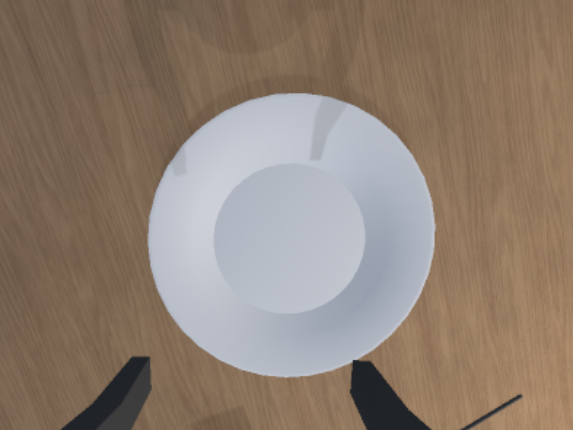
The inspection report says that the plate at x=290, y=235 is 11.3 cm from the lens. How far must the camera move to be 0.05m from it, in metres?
0.063
